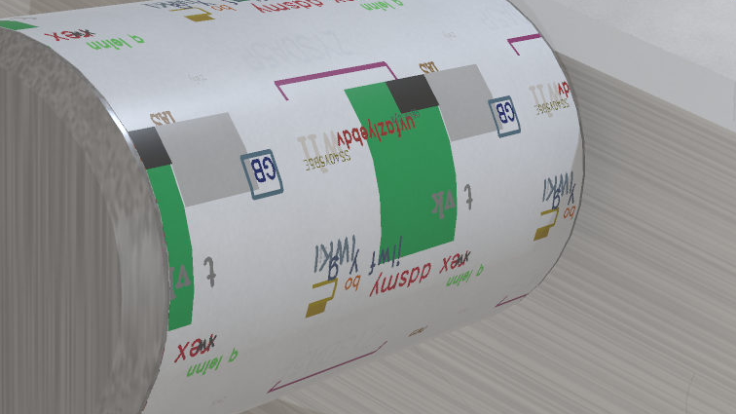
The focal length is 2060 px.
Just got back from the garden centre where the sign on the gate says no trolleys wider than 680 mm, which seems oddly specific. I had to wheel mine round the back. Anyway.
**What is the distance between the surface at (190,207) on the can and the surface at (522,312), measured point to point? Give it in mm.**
~147 mm

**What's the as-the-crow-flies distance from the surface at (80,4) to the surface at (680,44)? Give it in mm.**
~267 mm

